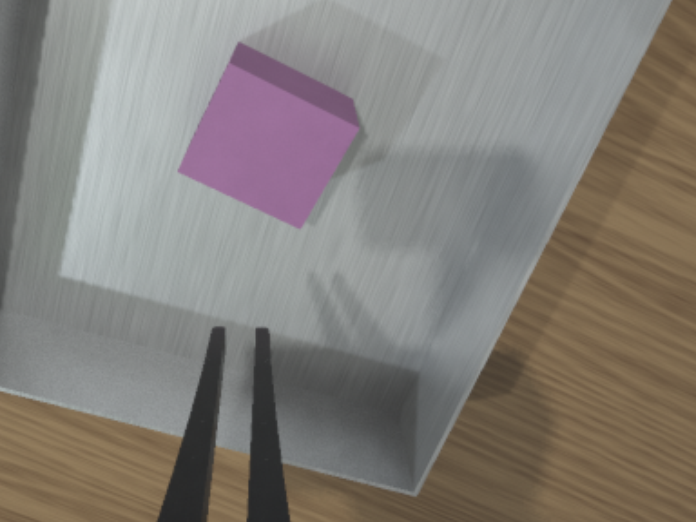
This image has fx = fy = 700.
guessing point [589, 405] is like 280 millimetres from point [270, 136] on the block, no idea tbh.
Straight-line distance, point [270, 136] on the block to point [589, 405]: 241 millimetres.
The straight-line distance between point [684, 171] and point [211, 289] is 230 millimetres.
